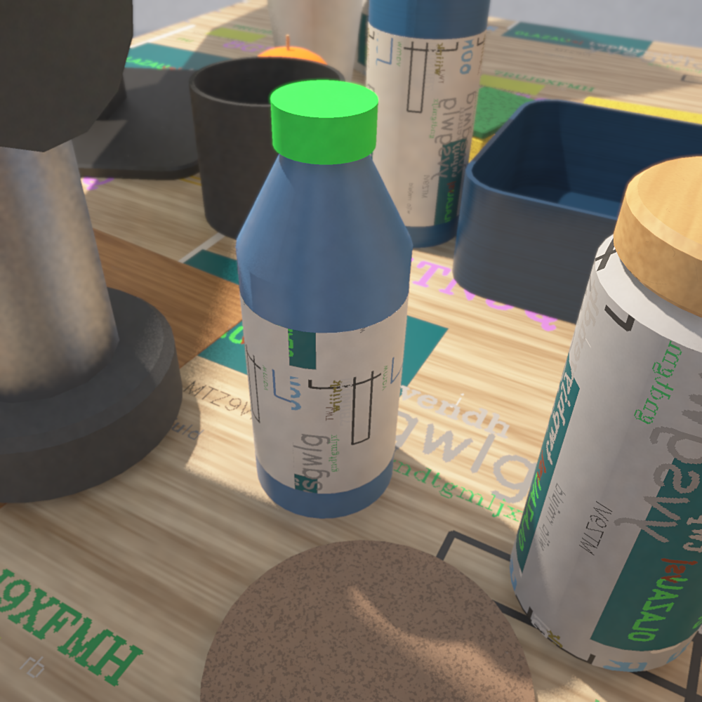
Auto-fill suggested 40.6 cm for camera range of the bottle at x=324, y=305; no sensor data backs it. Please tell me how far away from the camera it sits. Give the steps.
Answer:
True size ≈ 5.4 cm
Opposite edges: (240, 299), (408, 299)
Apparent size = 408 - 240 = 168 px
Focal length ≈ 690 px
Distance from the camera = focal length · true size / apparent size = 690 · 5.4 / 168 = 22.2 cm
